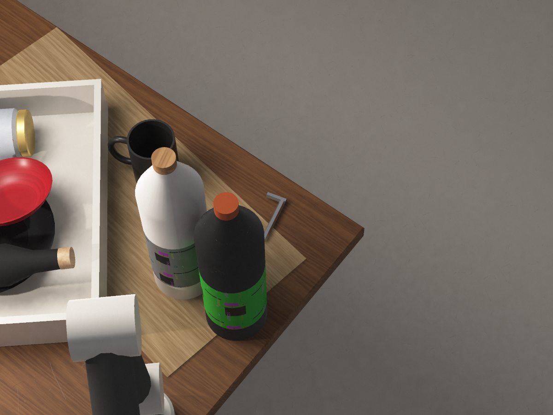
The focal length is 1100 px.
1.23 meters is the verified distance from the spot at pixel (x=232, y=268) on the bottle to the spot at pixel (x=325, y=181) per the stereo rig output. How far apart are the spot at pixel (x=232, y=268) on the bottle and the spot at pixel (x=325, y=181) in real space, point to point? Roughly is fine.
1.23 meters

